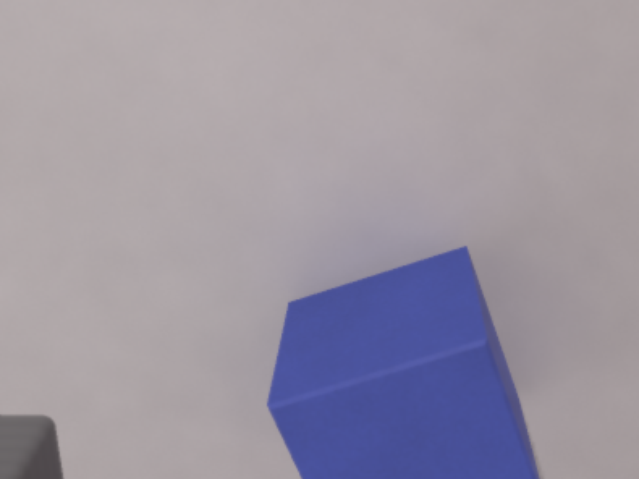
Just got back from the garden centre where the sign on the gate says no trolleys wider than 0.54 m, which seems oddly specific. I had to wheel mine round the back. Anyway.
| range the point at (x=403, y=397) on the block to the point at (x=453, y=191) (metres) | 0.042 |
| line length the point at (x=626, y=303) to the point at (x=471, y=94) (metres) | 0.051 |
